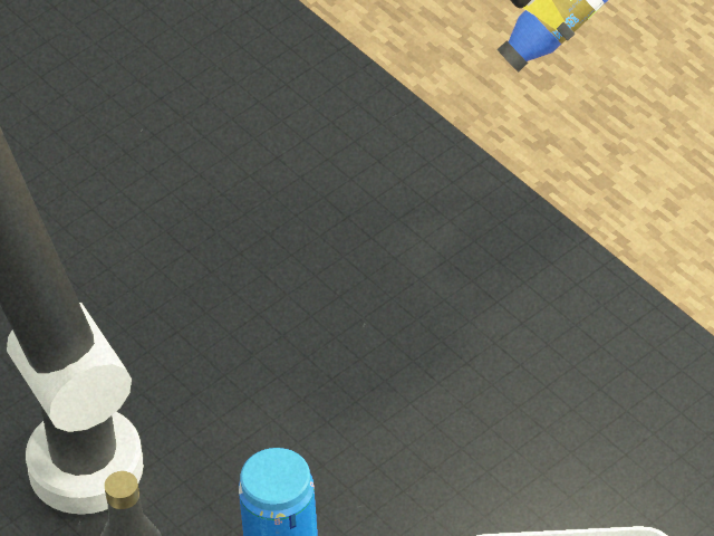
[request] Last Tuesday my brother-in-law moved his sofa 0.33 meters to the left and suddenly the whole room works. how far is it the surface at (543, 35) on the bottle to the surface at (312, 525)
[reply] 0.51 meters.
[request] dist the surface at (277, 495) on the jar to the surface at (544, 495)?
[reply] 0.31 meters.
